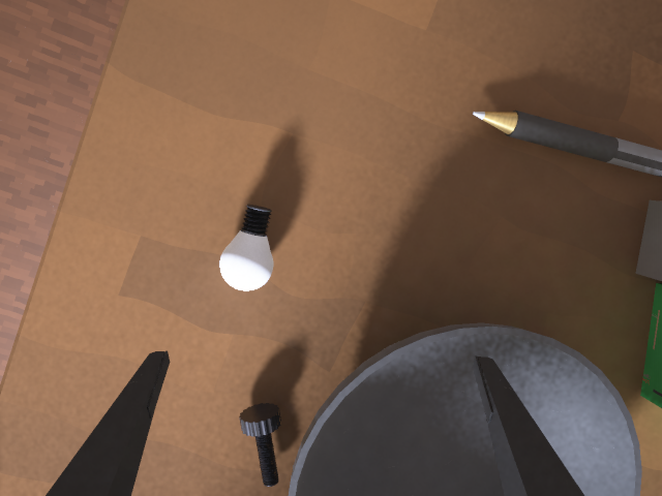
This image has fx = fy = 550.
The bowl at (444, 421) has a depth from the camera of 281 mm.
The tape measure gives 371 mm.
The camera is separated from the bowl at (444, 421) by 371 mm.
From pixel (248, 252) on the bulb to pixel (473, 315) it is 160 mm.
